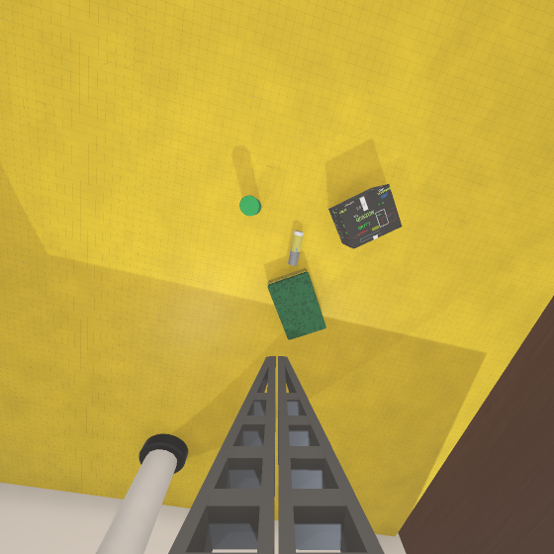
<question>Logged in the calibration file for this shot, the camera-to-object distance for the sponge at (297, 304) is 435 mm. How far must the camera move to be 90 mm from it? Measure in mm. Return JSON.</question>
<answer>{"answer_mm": 345}</answer>
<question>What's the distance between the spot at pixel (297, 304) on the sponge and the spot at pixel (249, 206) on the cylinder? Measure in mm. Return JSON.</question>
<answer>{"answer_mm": 206}</answer>
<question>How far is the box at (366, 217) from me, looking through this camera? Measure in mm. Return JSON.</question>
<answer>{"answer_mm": 356}</answer>
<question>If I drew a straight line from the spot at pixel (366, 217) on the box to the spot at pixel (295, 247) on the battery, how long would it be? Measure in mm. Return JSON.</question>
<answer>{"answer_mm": 133}</answer>
